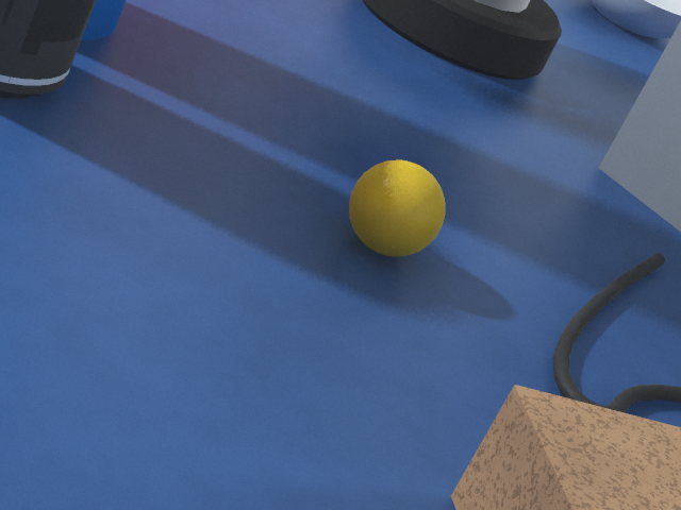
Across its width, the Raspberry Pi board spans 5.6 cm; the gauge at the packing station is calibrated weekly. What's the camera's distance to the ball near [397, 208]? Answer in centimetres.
About 70.1 cm
